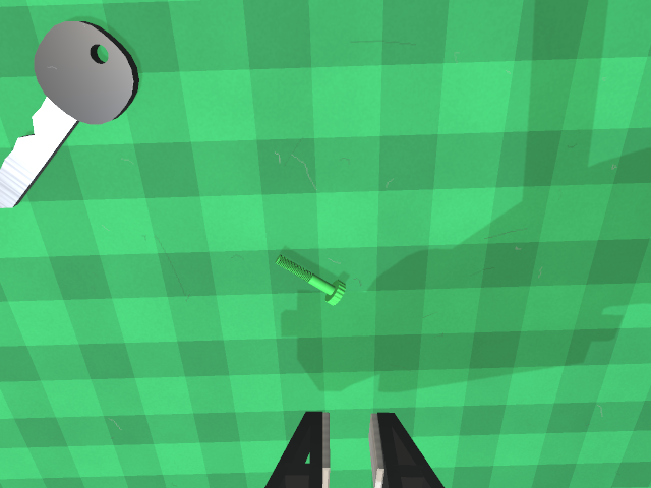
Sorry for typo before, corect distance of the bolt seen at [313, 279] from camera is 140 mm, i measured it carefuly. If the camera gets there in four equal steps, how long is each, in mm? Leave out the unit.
35
